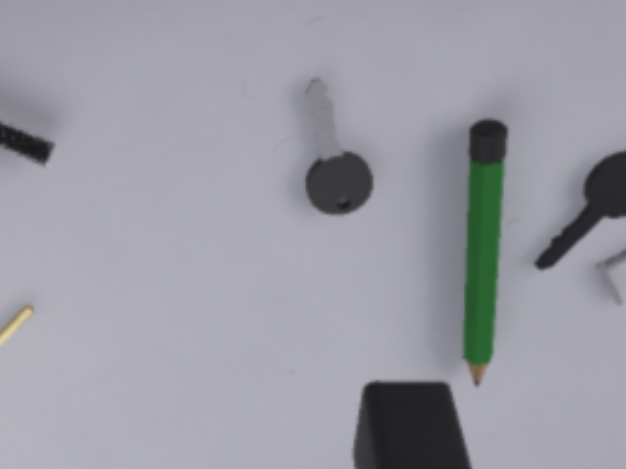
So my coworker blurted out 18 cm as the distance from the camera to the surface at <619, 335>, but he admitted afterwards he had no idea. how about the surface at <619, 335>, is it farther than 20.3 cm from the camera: yes
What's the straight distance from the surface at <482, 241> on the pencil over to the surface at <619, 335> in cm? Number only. 7.6
